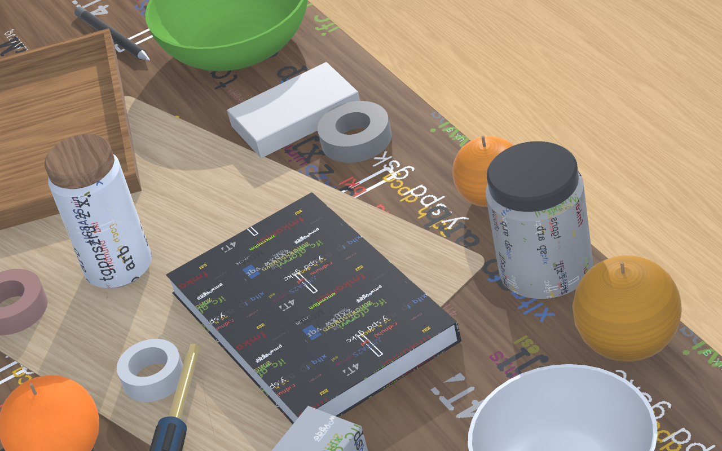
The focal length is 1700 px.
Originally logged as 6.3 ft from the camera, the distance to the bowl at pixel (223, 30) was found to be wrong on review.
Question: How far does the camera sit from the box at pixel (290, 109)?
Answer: 5.1 ft.

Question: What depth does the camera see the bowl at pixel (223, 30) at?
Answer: 5.6 ft.

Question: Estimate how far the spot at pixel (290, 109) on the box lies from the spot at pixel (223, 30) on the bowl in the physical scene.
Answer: 0.6 ft.

